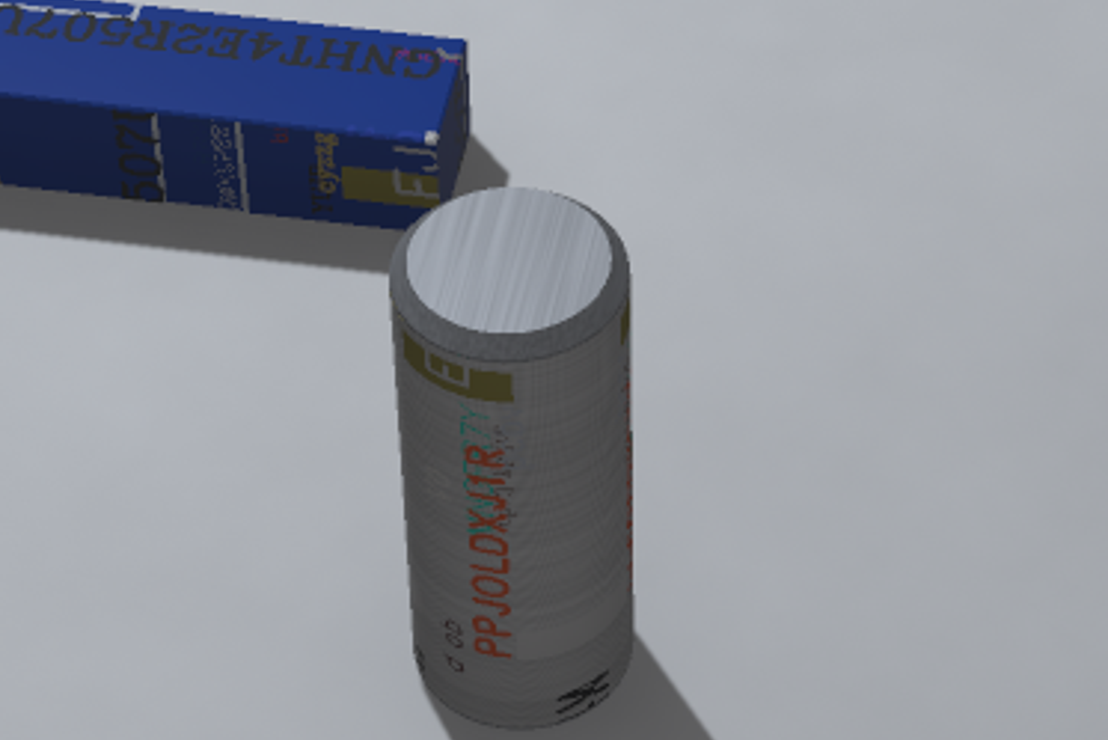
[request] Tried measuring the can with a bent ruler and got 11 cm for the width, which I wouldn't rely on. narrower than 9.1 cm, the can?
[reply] yes
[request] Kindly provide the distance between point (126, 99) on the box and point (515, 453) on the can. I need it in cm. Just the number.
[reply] 22.5
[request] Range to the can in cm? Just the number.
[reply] 83.9
